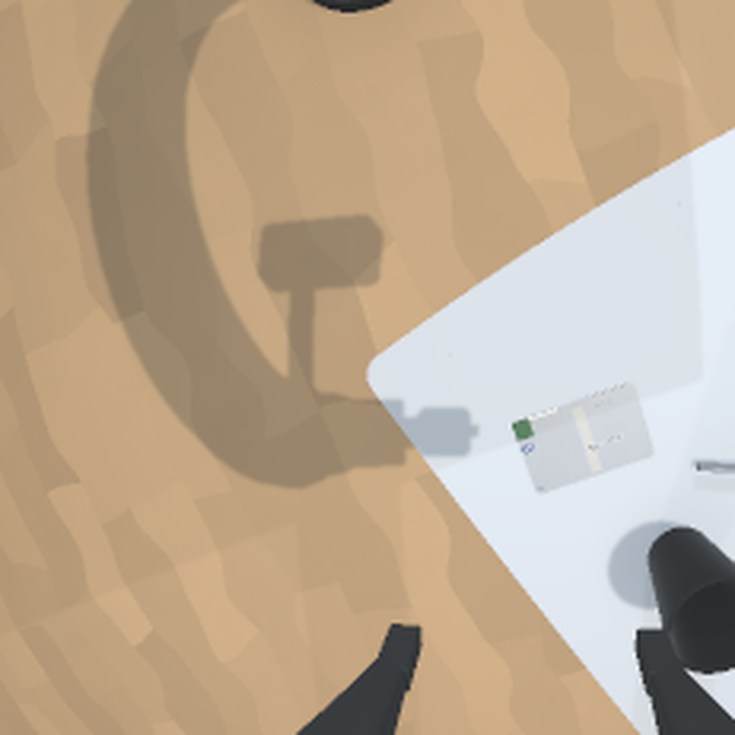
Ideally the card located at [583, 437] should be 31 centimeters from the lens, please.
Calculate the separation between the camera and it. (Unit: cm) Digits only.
40.1

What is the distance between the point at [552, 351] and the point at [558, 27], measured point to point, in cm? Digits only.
21.9

